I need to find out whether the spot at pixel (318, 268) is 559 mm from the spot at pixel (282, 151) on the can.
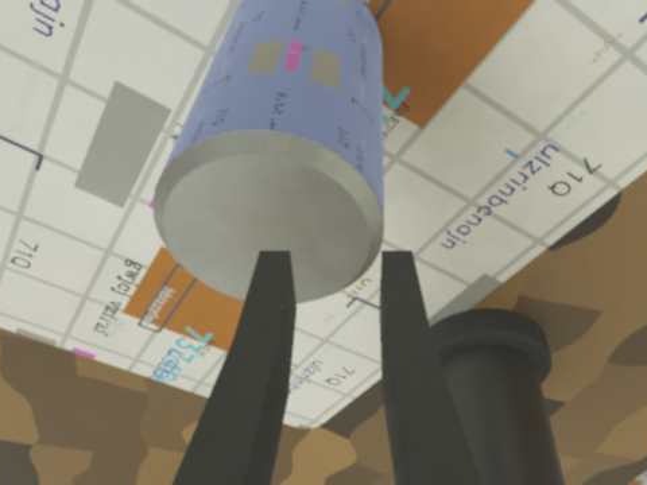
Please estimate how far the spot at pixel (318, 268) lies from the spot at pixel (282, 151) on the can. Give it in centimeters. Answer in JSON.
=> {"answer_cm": 4.2}
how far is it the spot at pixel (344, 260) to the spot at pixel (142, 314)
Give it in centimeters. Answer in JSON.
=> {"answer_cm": 26.1}
